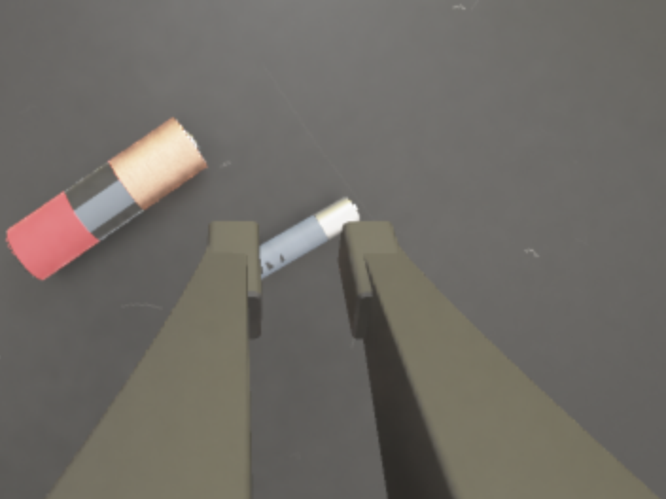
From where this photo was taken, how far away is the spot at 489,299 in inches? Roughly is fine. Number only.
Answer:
10
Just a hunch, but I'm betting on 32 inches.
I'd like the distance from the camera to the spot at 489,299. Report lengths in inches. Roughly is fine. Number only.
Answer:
10
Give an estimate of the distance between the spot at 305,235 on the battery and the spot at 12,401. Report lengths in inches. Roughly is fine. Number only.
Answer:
5
